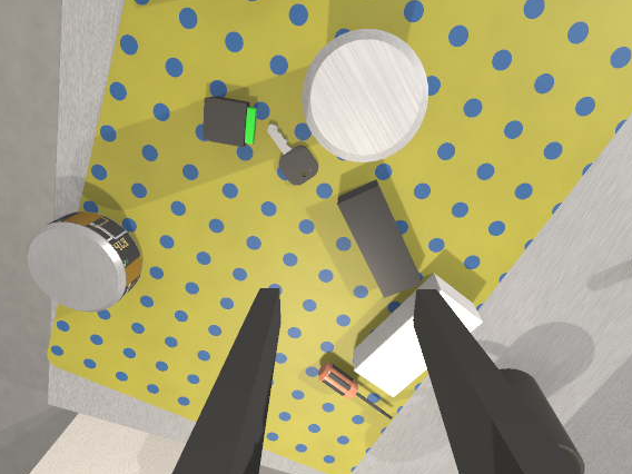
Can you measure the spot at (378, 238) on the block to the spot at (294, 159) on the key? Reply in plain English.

~91 millimeters

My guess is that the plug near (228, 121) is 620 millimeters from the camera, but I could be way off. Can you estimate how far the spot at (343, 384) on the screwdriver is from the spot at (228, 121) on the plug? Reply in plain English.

About 257 millimeters.

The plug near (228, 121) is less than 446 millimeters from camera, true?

Yes.

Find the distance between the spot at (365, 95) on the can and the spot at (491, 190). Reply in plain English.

About 187 millimeters.

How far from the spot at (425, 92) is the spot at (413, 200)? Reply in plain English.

About 159 millimeters, straight-line.

